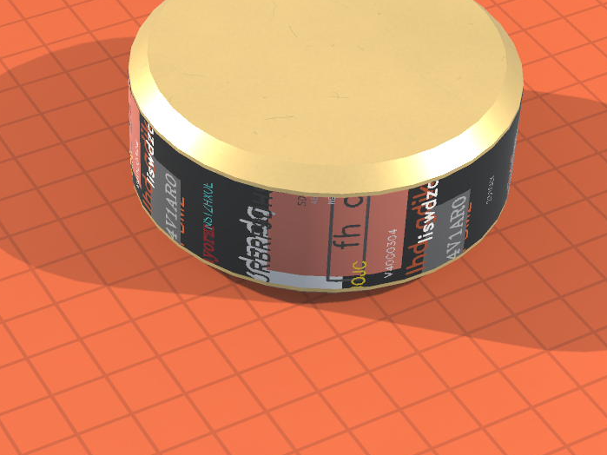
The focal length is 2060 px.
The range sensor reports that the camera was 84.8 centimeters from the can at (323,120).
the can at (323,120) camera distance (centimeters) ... 84.8
